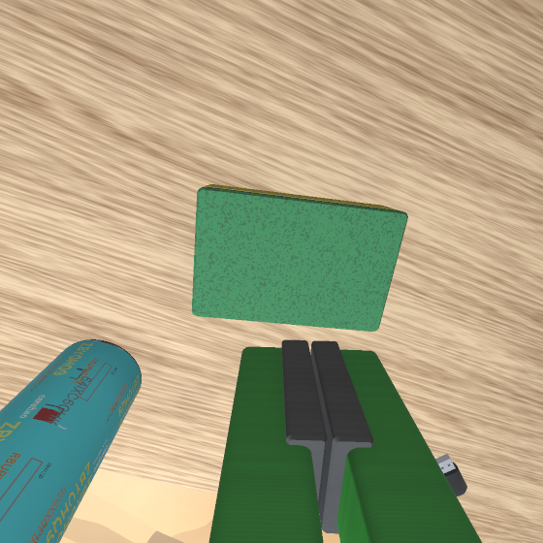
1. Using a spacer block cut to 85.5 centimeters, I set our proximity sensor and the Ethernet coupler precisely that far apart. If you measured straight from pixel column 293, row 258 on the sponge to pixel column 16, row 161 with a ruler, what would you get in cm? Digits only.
15.1
